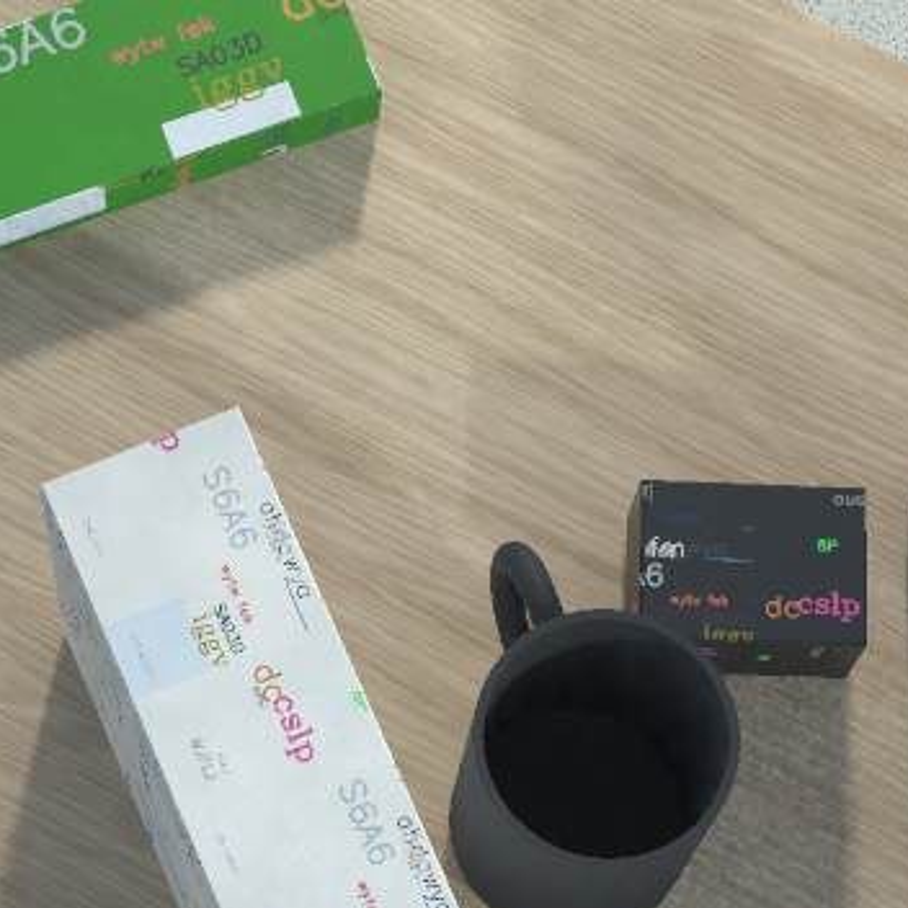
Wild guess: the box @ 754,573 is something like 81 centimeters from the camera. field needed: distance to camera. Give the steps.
Real size ≈ 7.2 cm
Endpoints: (628, 574), (865, 583)
Apparent size = √((865 − 628)² + (583 − 574)²) = 237 px
Focal length ≈ 3630 px
Distance from the camera = focal length × real size / apparent size = 3630 × 7.2 / 237 = 110.3 cm
